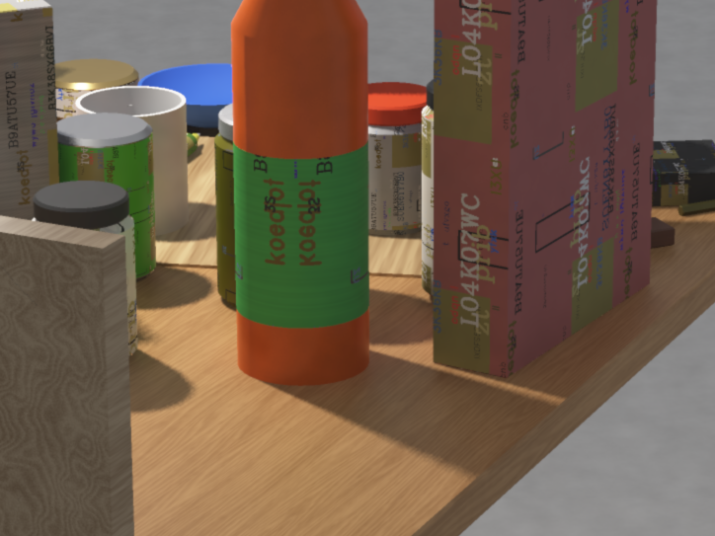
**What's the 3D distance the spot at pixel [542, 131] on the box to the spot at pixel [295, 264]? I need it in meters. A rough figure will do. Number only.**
0.2

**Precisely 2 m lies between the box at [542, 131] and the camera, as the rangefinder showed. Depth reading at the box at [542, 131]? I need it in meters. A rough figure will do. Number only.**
2

